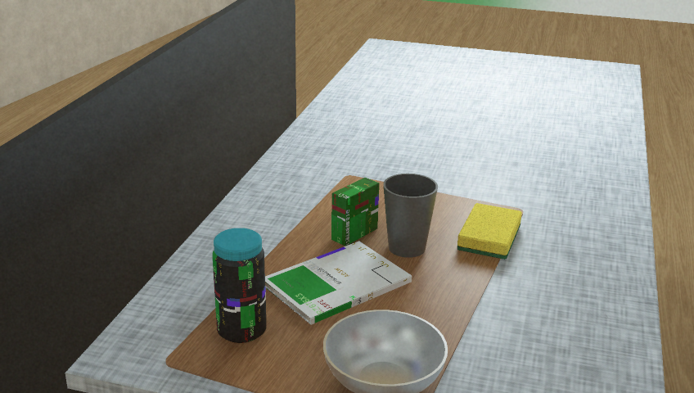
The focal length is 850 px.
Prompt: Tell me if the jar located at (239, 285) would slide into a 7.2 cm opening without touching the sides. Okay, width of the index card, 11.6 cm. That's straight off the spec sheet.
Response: yes

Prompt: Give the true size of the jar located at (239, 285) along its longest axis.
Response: 14.2 cm

